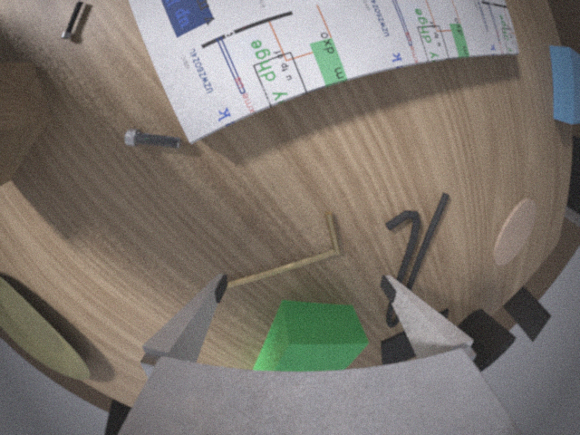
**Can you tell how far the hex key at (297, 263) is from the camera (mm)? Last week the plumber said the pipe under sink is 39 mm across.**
150 mm

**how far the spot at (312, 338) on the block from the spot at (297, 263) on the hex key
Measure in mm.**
52 mm

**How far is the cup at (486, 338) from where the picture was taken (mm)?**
202 mm

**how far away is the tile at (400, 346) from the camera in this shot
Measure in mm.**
231 mm

